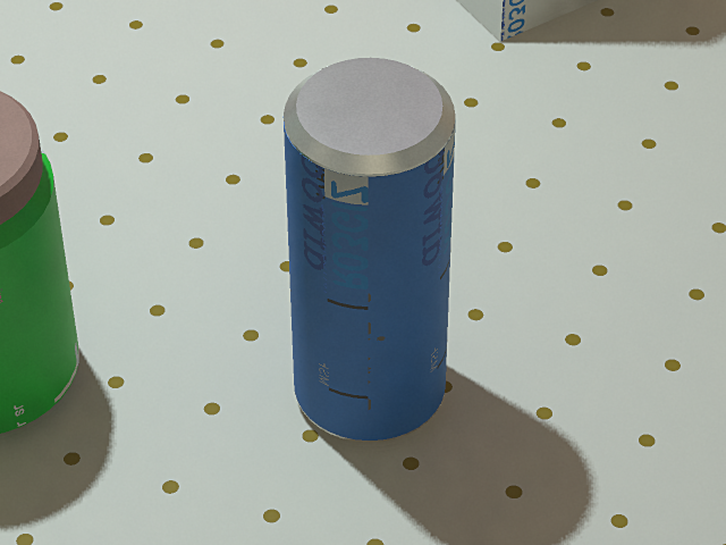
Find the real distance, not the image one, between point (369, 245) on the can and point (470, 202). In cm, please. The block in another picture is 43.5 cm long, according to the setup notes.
16.2 cm
